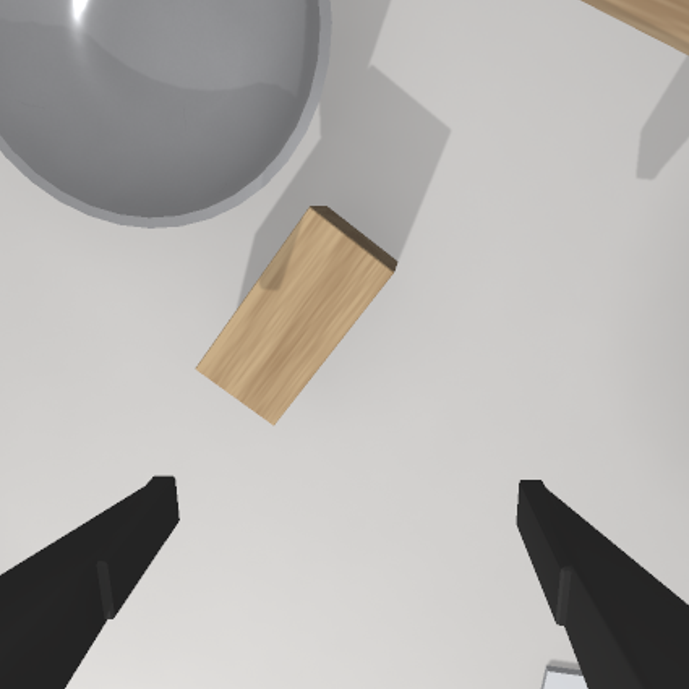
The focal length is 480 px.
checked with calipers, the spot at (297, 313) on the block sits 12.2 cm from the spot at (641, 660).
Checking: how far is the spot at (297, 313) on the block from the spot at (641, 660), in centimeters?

12.2 centimetres

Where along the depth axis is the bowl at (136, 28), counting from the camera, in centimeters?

16.6 centimetres

